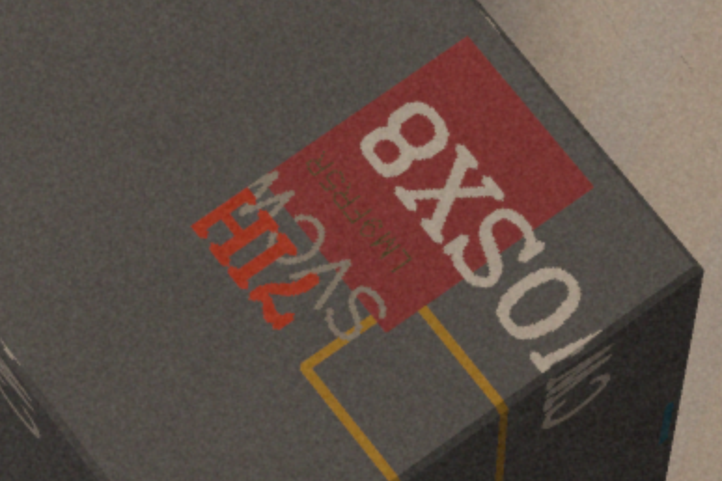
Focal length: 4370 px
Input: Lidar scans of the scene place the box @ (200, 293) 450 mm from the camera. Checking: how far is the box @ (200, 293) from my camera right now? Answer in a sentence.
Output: In camera coordinates, the box @ (200, 293) has a depth of 450 mm.
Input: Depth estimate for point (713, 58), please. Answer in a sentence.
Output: The camera sees point (713, 58) at a depth of 650 mm.
